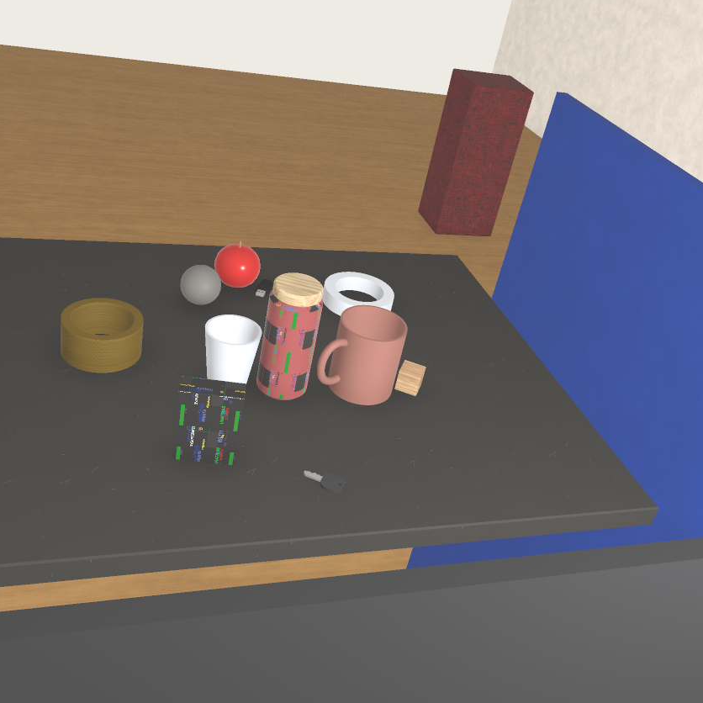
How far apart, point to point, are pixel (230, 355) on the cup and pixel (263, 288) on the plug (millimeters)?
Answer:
281 mm.
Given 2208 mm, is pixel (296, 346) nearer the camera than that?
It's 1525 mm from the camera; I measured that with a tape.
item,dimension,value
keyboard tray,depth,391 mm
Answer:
Yes.
